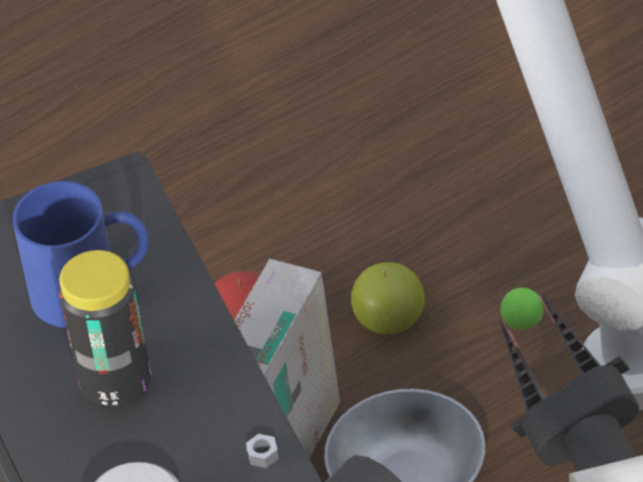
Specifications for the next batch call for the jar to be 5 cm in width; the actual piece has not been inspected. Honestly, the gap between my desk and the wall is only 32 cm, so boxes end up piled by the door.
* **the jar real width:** 7 cm.
